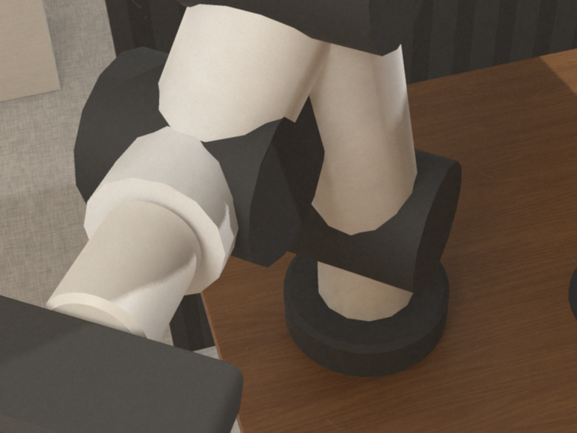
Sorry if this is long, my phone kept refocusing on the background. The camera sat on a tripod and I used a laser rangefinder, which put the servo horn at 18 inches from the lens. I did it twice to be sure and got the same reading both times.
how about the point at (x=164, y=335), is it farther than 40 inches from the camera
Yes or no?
yes
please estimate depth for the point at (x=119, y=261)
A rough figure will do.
16 inches
